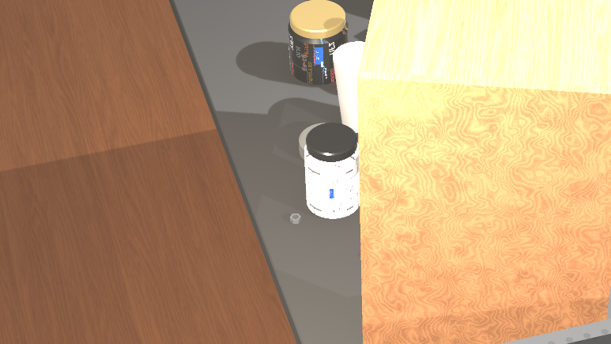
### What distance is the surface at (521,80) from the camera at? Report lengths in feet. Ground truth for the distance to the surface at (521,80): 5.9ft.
You said it's 5.9ft.

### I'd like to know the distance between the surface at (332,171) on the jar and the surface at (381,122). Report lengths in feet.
Straight line: 1.4ft.

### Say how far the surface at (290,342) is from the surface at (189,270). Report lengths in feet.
Straight line: 1ft.

